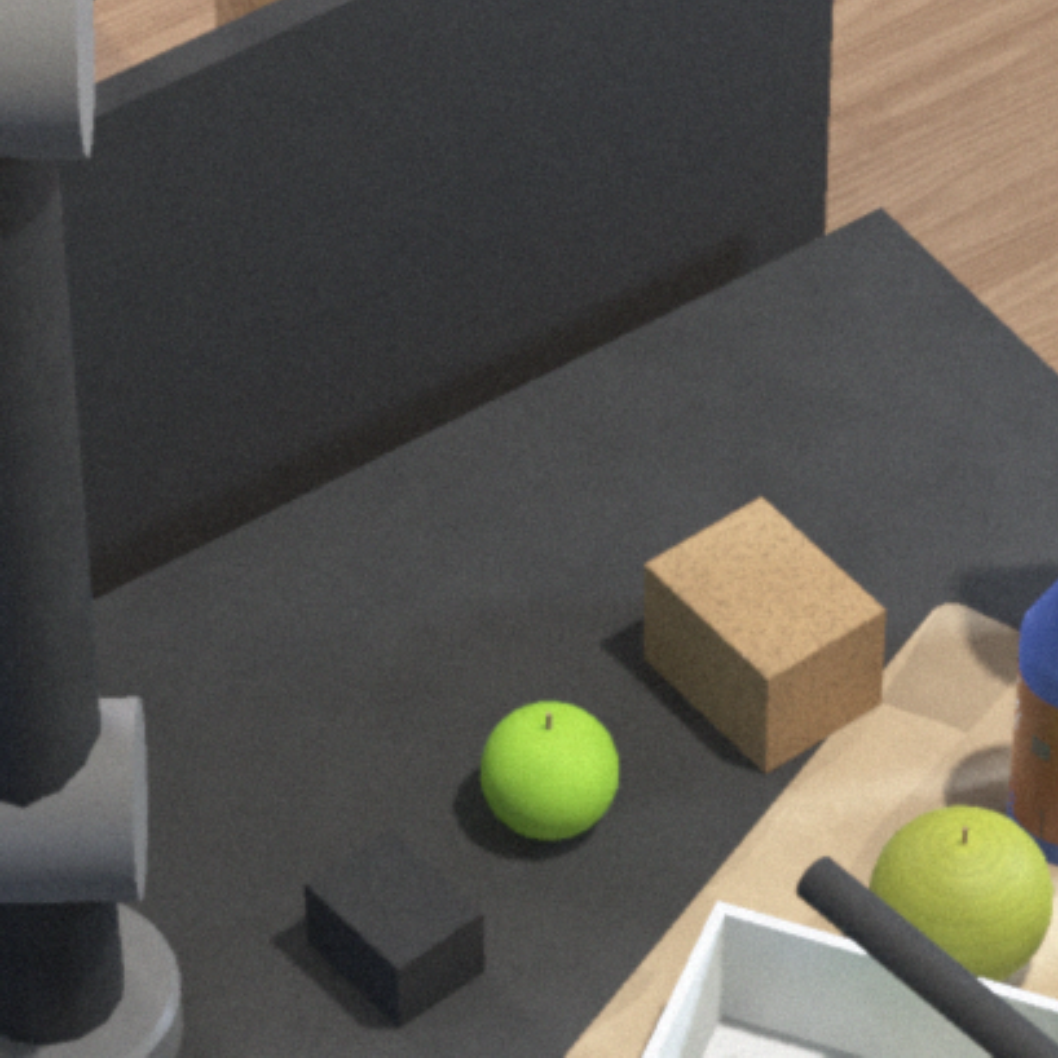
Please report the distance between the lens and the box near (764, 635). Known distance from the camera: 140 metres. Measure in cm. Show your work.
140 metres can't be right, so I'll go by the picture.
Actual span ≈ 11.6 cm
Endpoints: (674, 549), (853, 718)
Span in pixels = √((853 - 674)² + (718 - 549)²) = 246 px
Focal length ≈ 5960 px
Depth = focal length × actual span / span in pixels = 5960 × 11.6 / 246 = 281.0 cm
